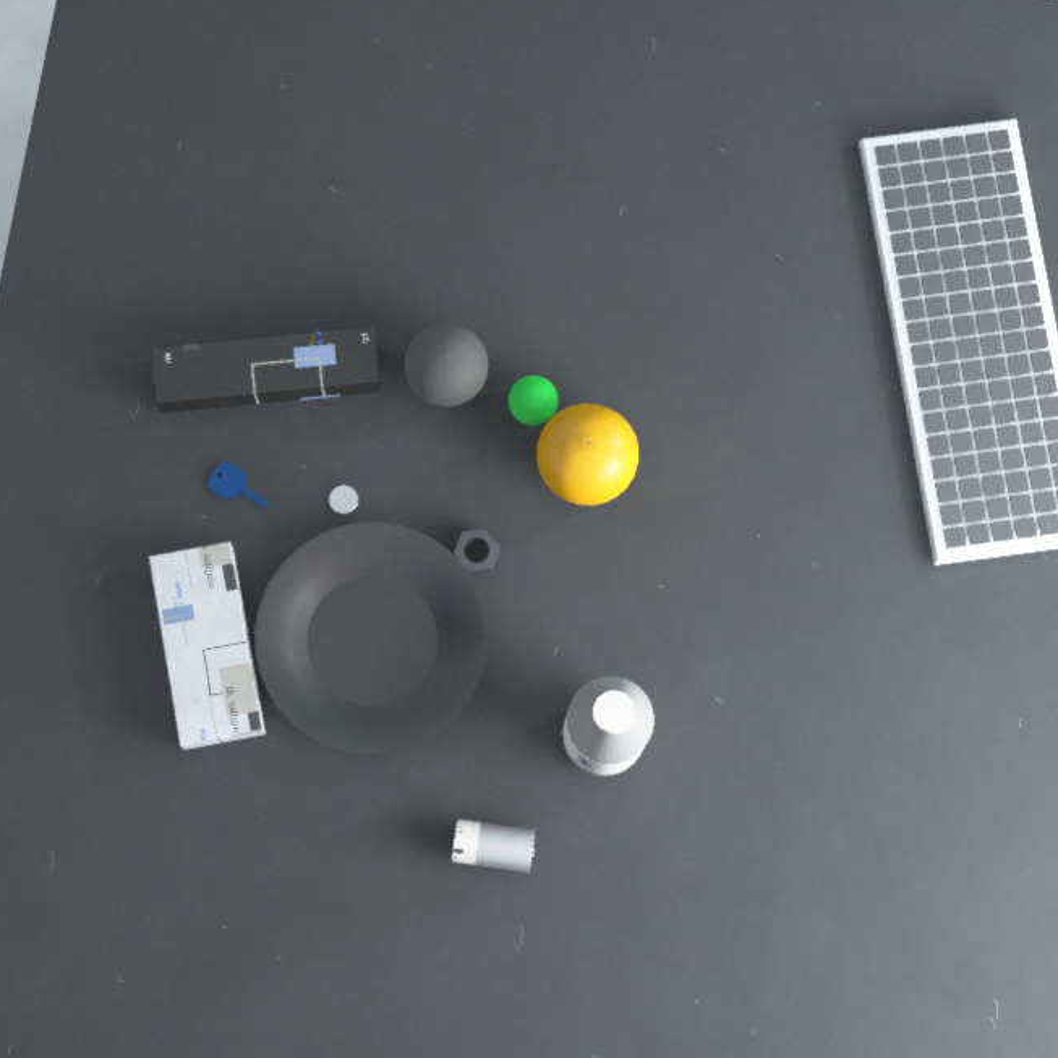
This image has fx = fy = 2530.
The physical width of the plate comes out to 18 centimeters.
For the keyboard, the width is 13 centimeters.
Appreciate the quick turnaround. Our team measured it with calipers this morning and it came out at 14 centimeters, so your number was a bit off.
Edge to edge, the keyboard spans 14 centimeters.
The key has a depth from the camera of 217 centimeters.
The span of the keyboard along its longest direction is 38 centimeters.
